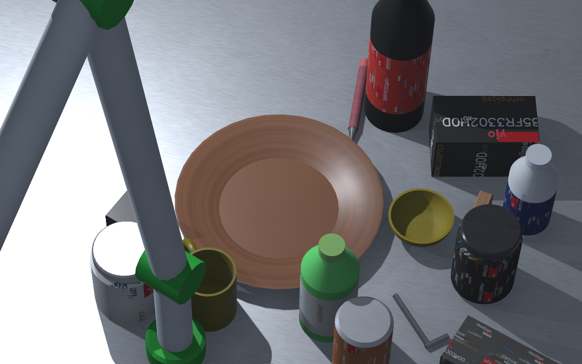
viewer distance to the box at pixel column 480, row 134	8 feet
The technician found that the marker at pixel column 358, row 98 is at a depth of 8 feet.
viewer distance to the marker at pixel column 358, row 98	8 feet
